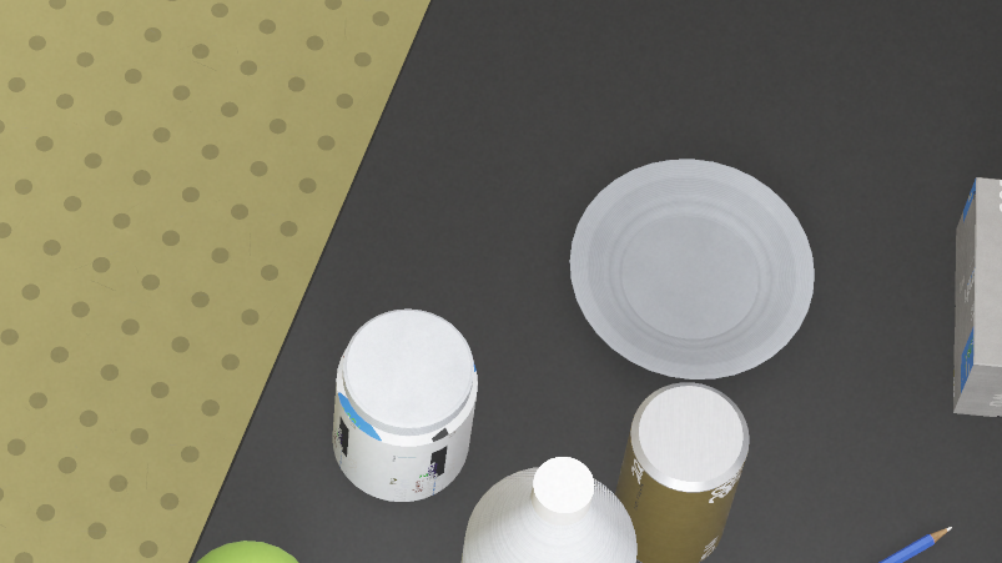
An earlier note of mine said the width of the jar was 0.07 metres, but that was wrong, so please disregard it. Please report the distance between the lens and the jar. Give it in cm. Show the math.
Physical size: about 7.7 cm
Endpoints: (335, 397), (473, 413)
Size in the image = sqrt((473 - 335)^2 + (413 - 397)^2) = 139 px
Focal length: about 3710 px
Depth = focal length * physical size / size in the image = 3710 * 7.7 / 139 = 205.5 cm
